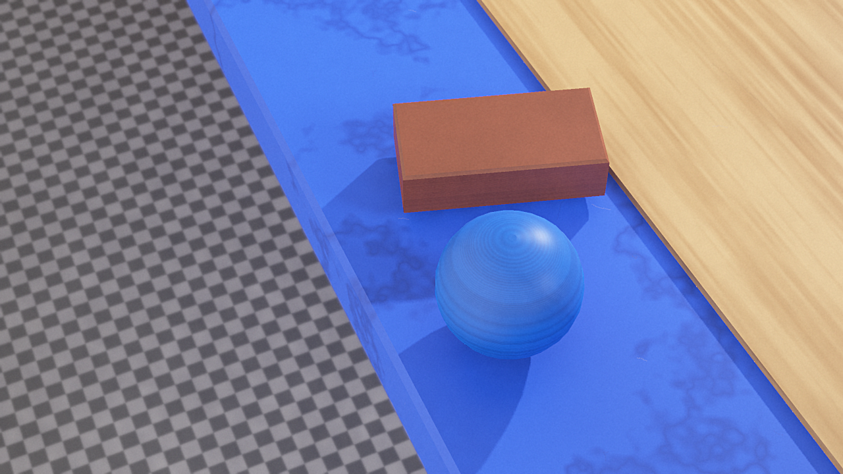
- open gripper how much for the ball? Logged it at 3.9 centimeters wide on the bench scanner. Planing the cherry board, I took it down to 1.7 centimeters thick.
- 3.9 centimeters.
